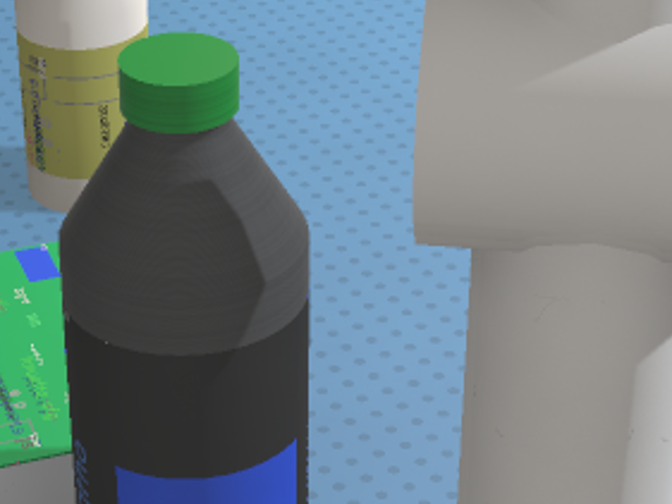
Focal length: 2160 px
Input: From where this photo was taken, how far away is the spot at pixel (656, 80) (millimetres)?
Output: roughly 449 millimetres
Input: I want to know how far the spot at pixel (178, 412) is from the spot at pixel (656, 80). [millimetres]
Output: roughly 164 millimetres
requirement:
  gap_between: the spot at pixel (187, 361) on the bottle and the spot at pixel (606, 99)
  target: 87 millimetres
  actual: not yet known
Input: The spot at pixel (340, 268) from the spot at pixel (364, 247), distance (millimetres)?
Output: roughly 17 millimetres
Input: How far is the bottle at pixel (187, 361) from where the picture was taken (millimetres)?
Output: roughly 541 millimetres
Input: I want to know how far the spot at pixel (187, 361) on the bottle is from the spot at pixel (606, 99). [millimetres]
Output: roughly 143 millimetres
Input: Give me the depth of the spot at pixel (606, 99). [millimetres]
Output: roughly 450 millimetres
